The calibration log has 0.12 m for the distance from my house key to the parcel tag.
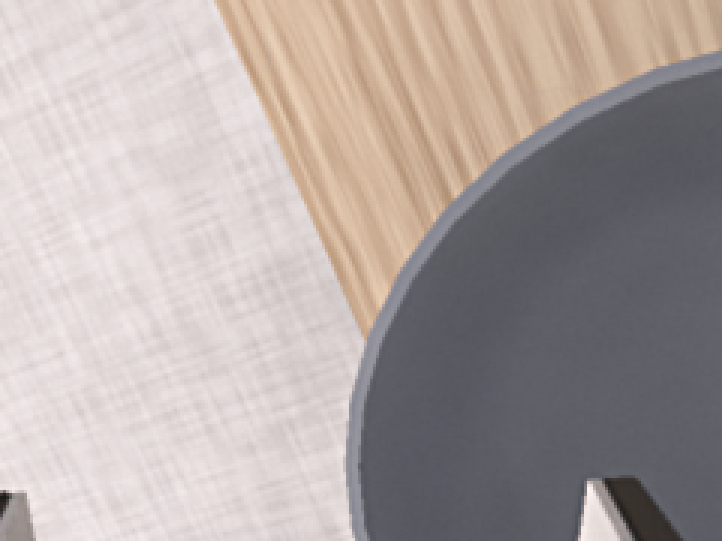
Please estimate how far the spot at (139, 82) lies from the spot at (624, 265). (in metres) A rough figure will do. 0.14
